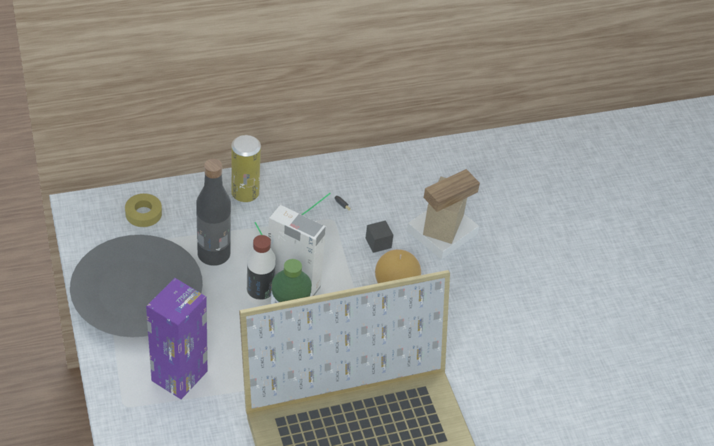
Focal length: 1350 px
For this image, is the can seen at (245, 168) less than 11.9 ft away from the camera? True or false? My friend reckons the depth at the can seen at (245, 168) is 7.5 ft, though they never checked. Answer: true
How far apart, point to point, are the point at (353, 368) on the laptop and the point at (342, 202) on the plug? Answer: 1.4 ft
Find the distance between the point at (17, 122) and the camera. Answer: The camera is 12.5 ft from the point at (17, 122).
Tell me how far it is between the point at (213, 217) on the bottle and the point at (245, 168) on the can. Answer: Estimated: 0.5 ft.
